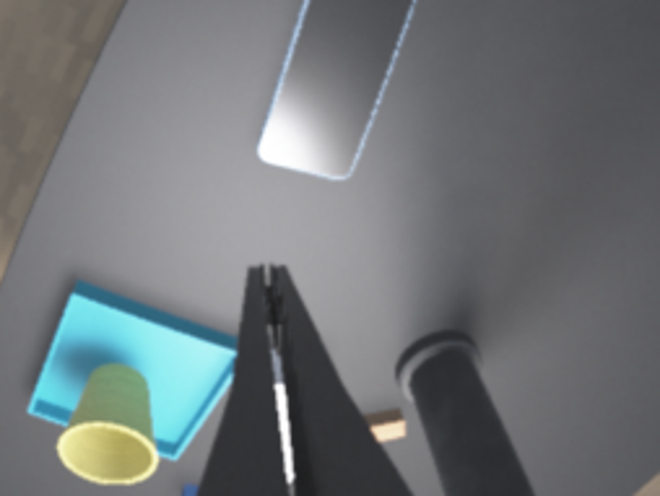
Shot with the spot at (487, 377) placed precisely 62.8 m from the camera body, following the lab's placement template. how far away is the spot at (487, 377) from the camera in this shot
I think there's been a mix-up: it looks like 62.8 cm, not 62.8 m.
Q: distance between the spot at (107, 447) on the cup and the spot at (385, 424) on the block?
28.7 cm.
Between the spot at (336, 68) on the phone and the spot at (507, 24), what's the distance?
14.4 cm.
